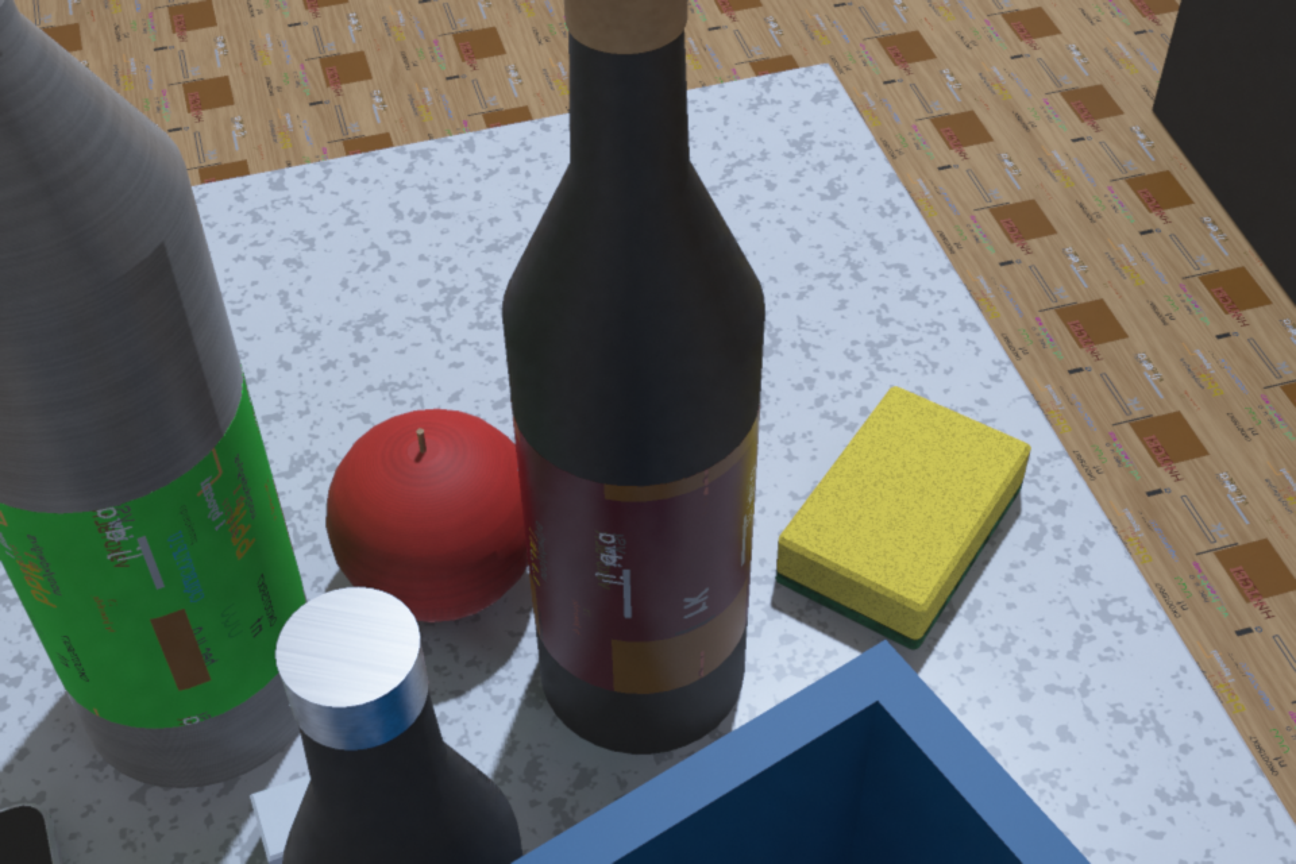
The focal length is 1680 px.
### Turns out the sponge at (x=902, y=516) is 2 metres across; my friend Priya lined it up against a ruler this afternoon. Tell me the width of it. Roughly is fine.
That 2 metres doesn't fit this picture. I'd estimate 0.06 metres.

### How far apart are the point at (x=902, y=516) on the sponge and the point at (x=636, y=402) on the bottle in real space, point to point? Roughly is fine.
0.2 metres.

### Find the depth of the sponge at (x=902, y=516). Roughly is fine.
0.63 metres.

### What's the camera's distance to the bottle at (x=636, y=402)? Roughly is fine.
0.46 metres.

